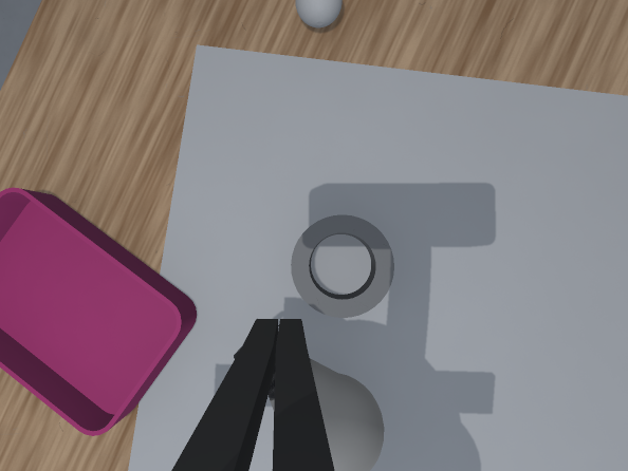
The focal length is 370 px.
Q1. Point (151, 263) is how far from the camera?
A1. 19.9cm

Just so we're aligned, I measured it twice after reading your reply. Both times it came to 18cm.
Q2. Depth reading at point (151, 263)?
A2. 18cm

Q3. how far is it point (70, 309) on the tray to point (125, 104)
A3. 10.6cm

